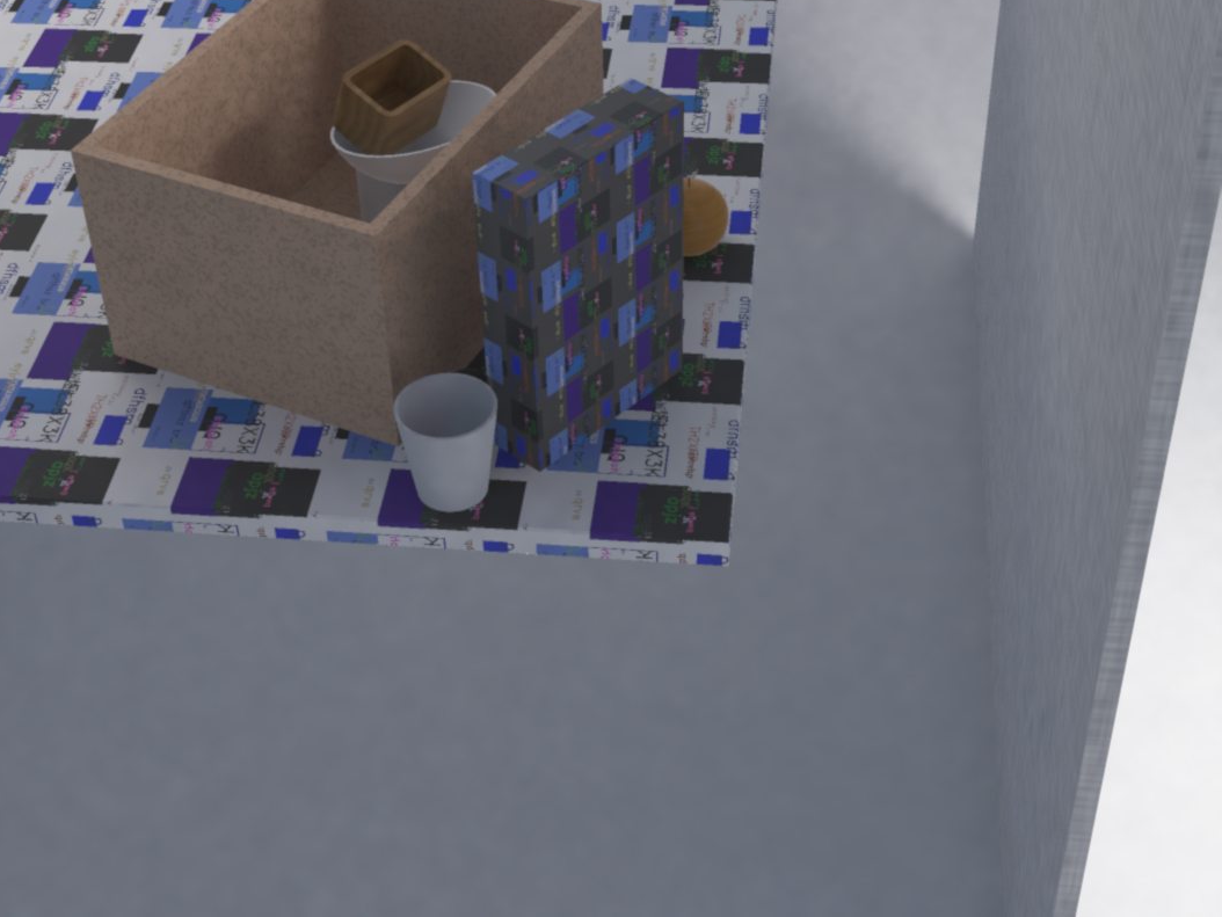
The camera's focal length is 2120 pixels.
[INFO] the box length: 0.29 m
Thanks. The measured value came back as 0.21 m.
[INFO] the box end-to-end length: 0.21 m
